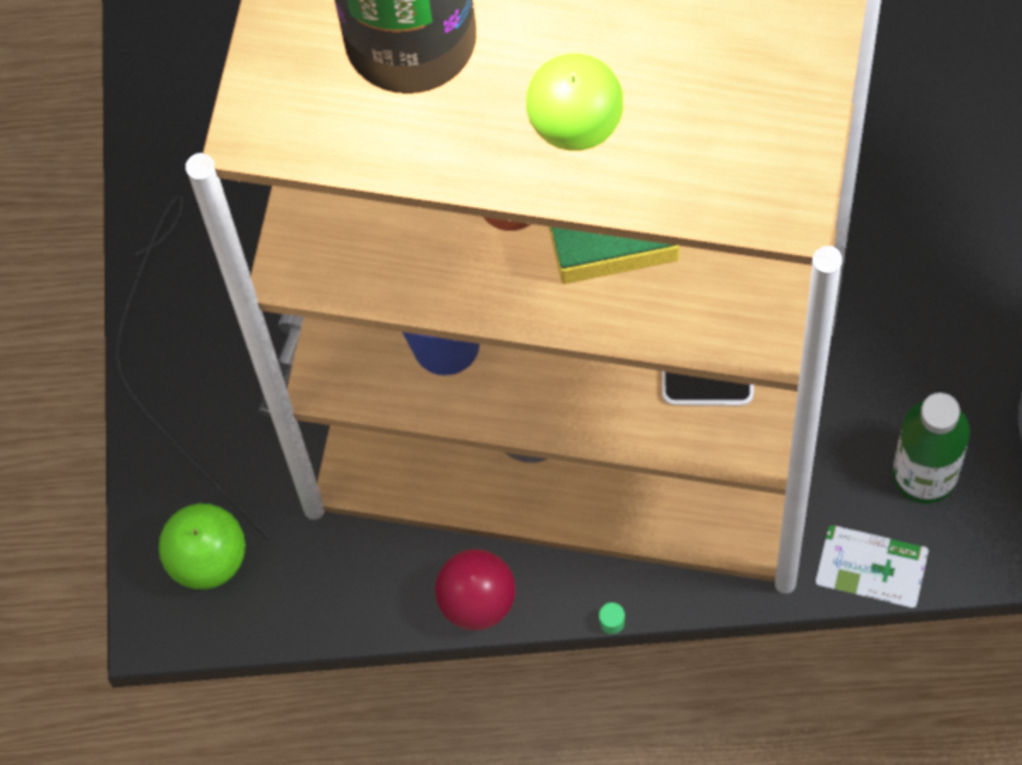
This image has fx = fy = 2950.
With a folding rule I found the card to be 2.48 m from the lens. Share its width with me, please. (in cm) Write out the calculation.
Depth ≈ 248.0 cm (your figure)
Endpoints: (865, 594), (879, 537)
Size in pixels = √((879 − 865)² + (594 − 537)²) = 59 px
Real size = depth × size in pixels ÷ focal length = 248.0 × 59 ÷ 2950 = 5.0 cm
